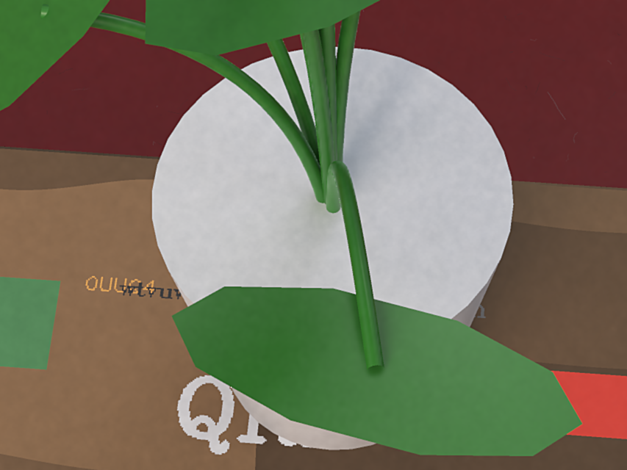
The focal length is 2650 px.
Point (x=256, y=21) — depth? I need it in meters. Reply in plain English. It's roughly 0.55 meters from the lens.
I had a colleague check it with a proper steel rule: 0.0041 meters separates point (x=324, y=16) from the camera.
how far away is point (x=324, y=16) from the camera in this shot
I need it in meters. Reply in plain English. 0.0041 meters can't be right. It looks like about 0.55 meters.
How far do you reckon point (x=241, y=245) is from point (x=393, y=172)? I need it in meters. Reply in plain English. Just about 0.05 meters.
